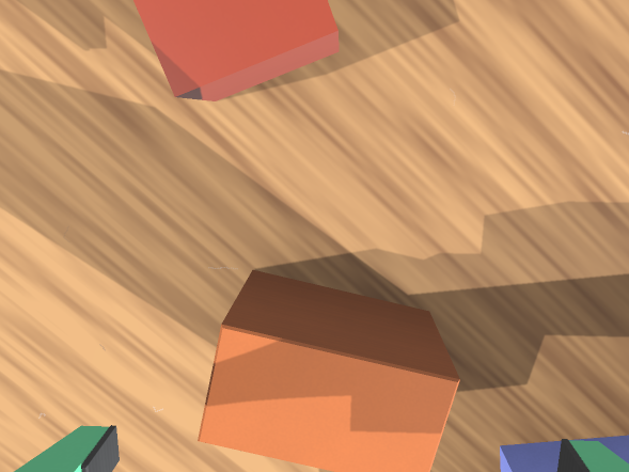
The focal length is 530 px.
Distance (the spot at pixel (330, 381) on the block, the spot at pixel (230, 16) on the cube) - 94 mm
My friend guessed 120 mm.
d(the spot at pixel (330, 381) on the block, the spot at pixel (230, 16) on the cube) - 94 mm
